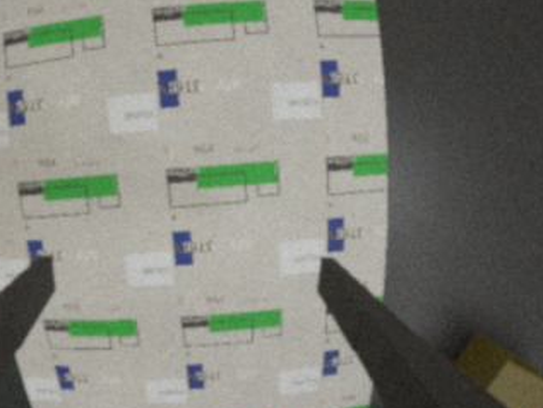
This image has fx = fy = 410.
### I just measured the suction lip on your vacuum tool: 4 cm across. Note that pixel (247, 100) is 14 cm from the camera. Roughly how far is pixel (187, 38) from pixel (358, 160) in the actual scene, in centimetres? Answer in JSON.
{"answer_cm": 8}

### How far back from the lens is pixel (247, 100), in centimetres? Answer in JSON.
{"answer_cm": 14}

